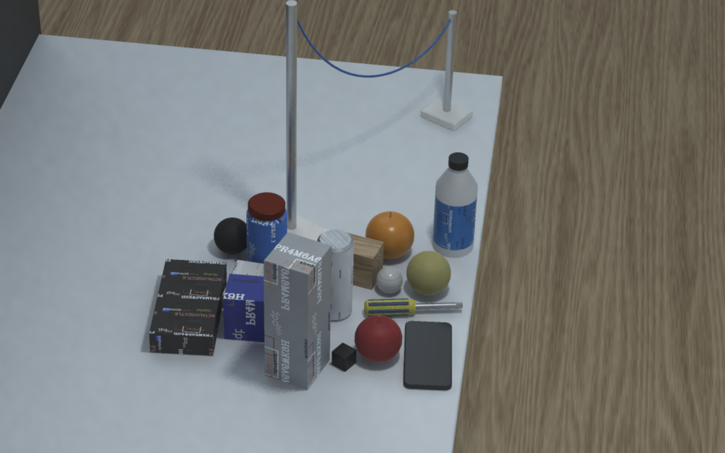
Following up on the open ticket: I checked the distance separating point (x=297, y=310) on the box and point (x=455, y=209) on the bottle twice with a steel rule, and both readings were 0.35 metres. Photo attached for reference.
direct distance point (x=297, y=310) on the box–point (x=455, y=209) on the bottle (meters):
0.35
